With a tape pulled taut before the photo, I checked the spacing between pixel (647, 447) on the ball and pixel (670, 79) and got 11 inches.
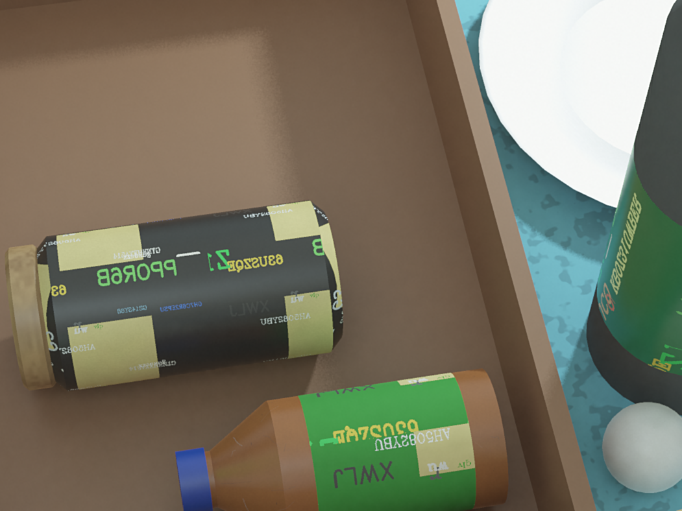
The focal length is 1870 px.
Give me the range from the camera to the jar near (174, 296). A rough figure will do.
The depth is 47 inches.
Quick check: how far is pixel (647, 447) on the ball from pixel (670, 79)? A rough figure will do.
From what you told me, 11 inches.
